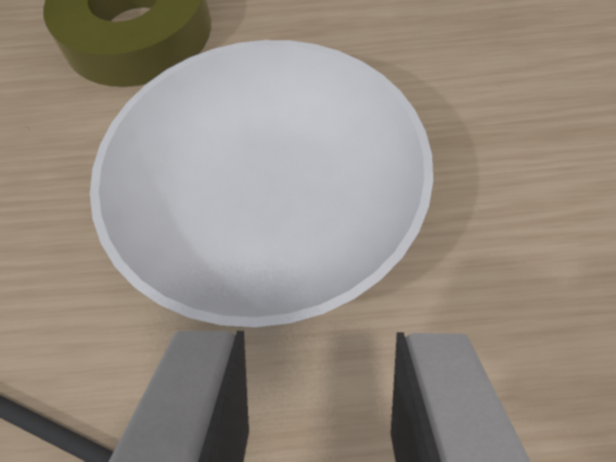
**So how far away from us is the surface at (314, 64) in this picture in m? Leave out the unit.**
0.207

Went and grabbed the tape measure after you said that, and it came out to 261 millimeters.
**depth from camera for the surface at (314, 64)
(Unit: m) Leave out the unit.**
0.261

